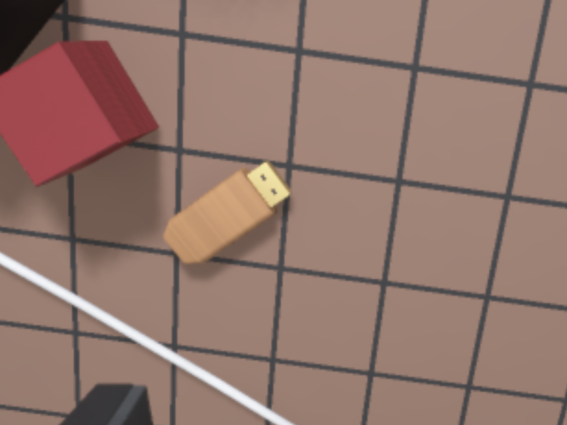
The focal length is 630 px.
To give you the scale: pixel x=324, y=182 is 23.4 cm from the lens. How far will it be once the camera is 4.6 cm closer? 18.8 cm
